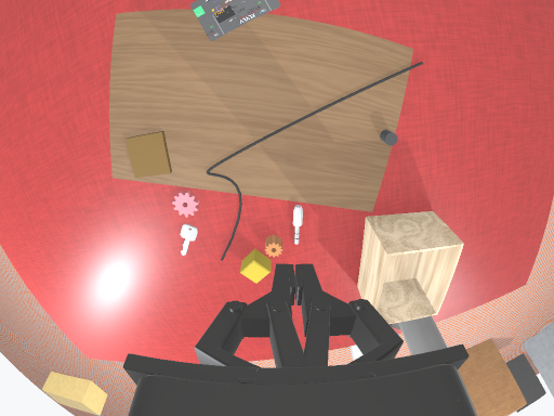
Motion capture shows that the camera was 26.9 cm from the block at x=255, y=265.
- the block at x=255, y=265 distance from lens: 26.9 cm
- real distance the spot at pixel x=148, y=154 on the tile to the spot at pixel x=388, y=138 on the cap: 21.7 cm
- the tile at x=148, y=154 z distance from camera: 23.3 cm
